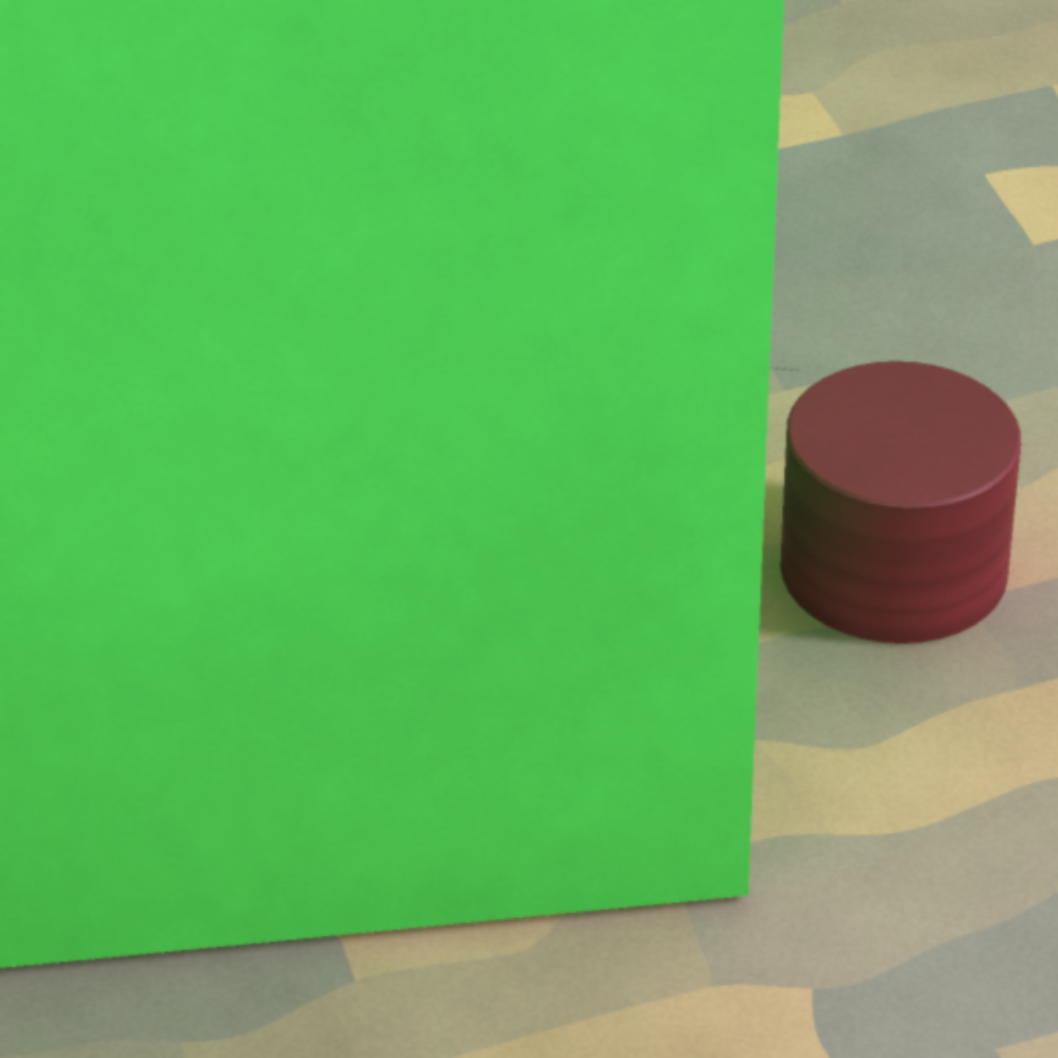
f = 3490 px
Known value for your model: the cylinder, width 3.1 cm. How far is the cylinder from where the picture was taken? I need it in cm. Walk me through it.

Real span ≈ 3.1 cm (given)
Opposite edges: (783, 497), (1014, 507)
Span in pixels = sqrt((1014 - 783)^2 + (507 - 497)^2) = 231 px
Depth = focal length * real span / span in pixels = 3490 * 3.1 / 231 = 46.8 cm
